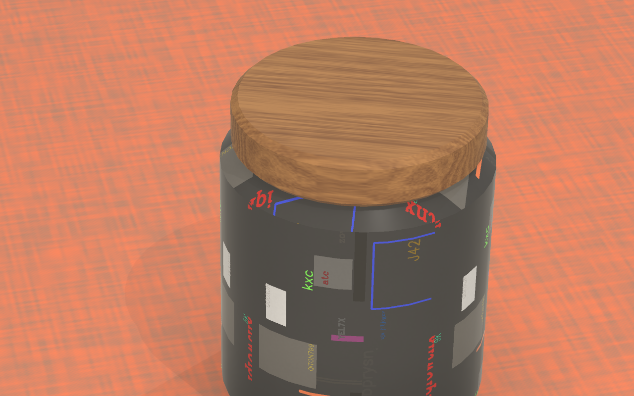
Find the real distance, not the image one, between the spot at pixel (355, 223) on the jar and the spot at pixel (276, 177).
2.5 cm.
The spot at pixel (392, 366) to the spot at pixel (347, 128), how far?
7.1 cm.
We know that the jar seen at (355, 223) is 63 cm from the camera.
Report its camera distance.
63 cm.
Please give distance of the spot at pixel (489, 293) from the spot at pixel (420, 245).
12 cm.
